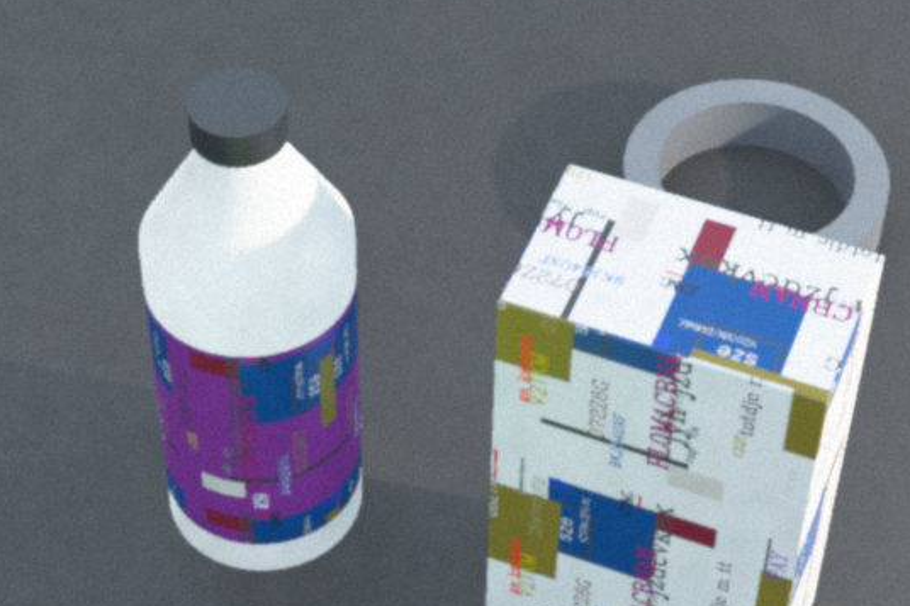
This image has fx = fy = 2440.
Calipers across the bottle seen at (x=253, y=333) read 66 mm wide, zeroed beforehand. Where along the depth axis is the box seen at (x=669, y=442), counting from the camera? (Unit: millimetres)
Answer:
706
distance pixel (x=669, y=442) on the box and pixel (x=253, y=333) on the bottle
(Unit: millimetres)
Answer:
134
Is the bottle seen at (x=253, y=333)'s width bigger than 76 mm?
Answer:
nope
